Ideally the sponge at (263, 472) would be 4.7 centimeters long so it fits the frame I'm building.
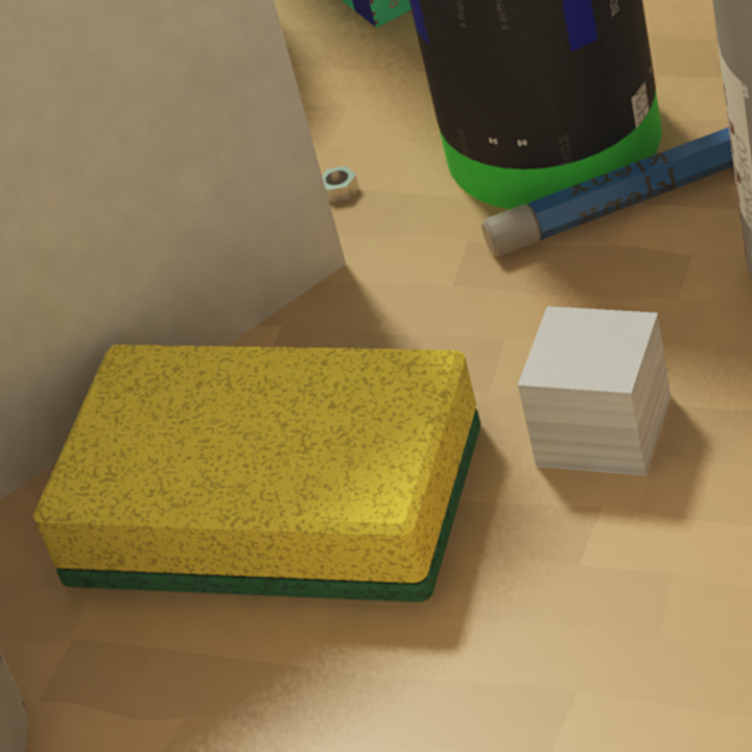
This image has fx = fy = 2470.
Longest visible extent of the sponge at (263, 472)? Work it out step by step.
Depth ≈ 60.5 cm
Opposite edges: (58, 459), (465, 477)
Size in pixels = √((465 − 58)² + (477 − 459)²) = 407 px
Physical size = depth × size in pixels ÷ focal length = 60.5 × 407 ÷ 2470 = 10.0 cm
